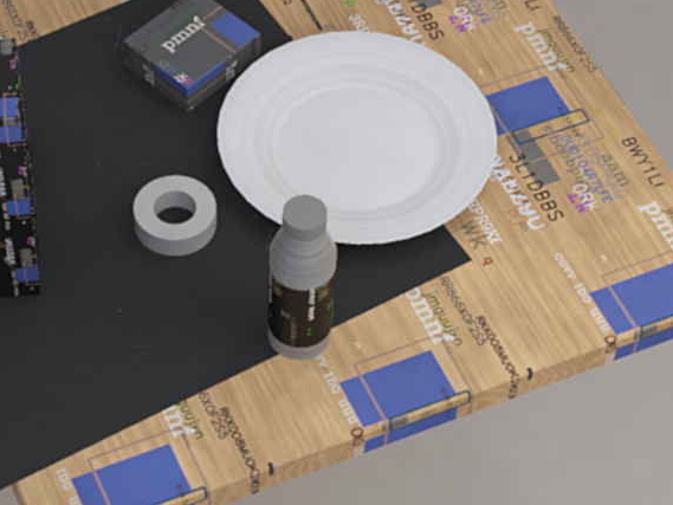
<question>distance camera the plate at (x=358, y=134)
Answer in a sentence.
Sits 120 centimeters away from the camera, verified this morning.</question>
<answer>The plate at (x=358, y=134) is at a depth of 120 centimeters.</answer>
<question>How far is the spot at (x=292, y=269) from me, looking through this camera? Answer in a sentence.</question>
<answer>Relative to the camera, the spot at (x=292, y=269) sits at a depth of 105 centimeters.</answer>
